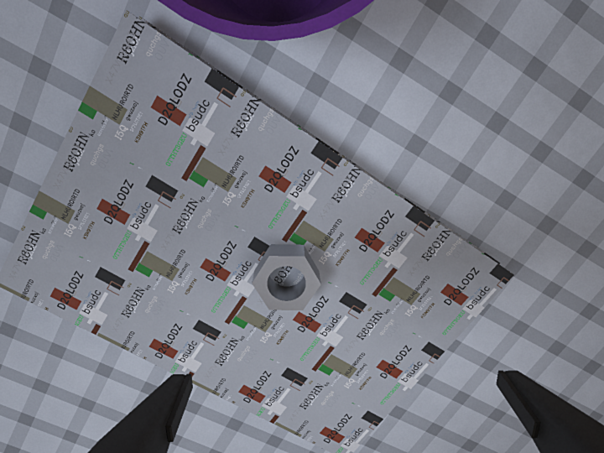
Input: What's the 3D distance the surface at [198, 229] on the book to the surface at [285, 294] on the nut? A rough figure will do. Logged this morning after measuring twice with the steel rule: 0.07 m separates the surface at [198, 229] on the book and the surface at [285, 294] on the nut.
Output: 0.07 m.
